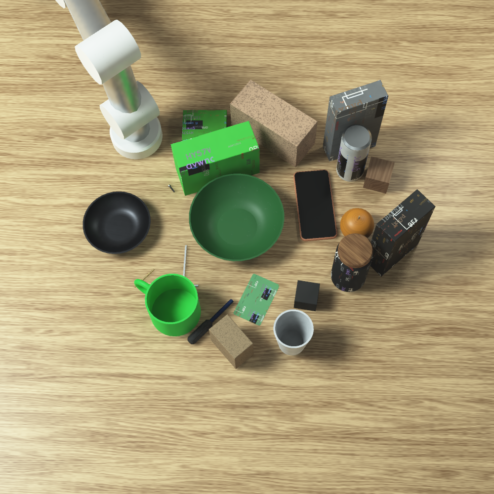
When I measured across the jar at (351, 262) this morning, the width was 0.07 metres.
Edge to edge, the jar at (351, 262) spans 0.07 metres.
